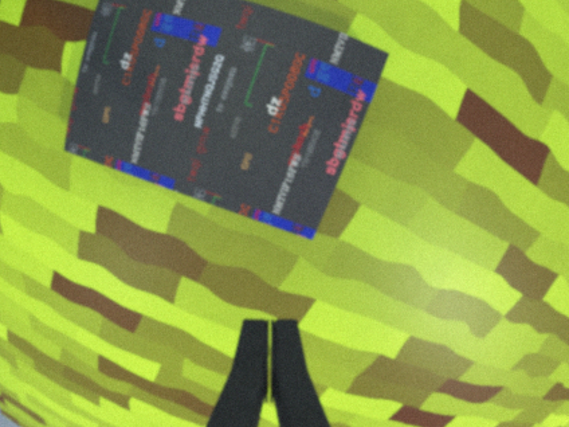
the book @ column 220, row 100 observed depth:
21.7 cm
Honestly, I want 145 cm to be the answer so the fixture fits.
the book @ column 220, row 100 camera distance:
21.7 cm
